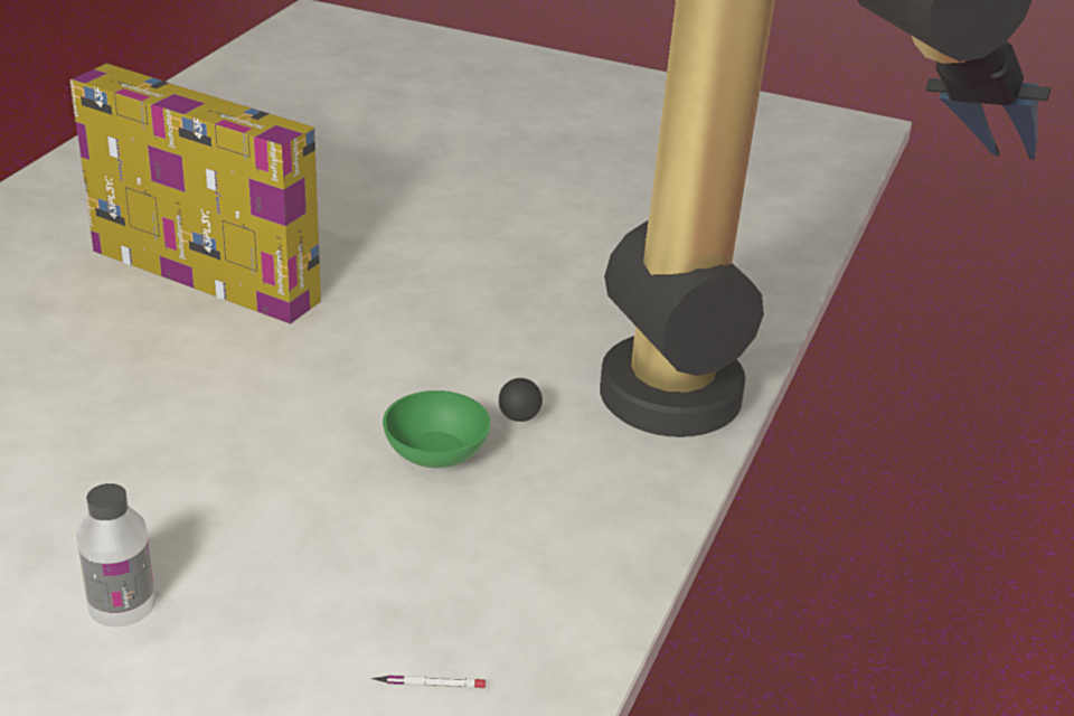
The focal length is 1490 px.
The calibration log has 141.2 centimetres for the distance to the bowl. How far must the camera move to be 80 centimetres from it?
61.2 centimetres
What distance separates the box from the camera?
153.3 centimetres
